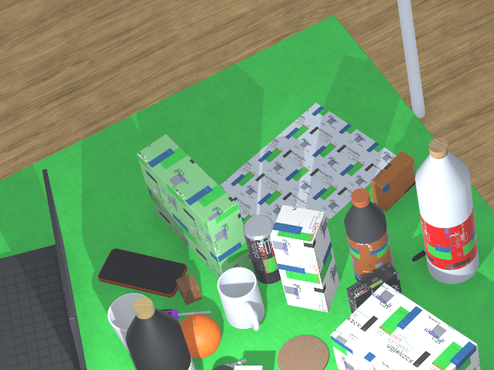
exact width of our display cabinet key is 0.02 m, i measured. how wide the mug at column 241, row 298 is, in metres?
roughly 0.06 m
